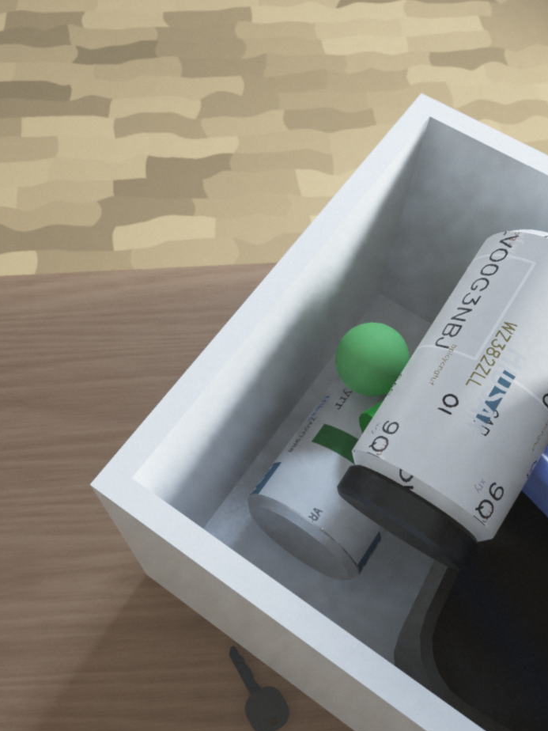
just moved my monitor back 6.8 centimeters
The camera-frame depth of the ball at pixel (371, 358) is 38.1 centimeters.
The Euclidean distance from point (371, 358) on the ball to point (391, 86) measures 132.2 centimeters.
